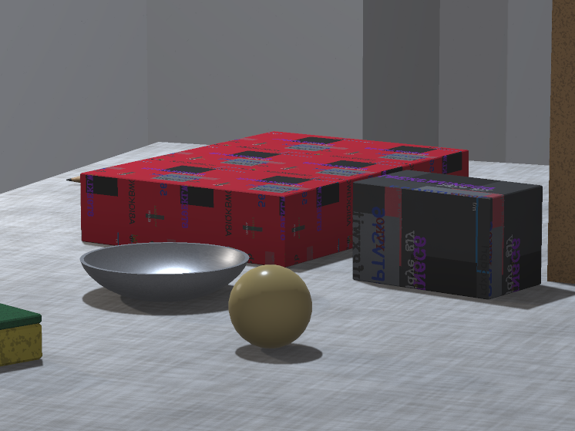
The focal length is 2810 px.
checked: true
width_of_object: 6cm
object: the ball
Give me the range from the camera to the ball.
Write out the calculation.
Physical size ≈ 6.0 cm (from the question)
Opposite edges: (229, 306), (311, 306)
Apparent size = 311 − 229 = 82 px
Distance from the camera = focal length × physical size / apparent size = 2810 × 6.0 / 82 = 205.6 cm
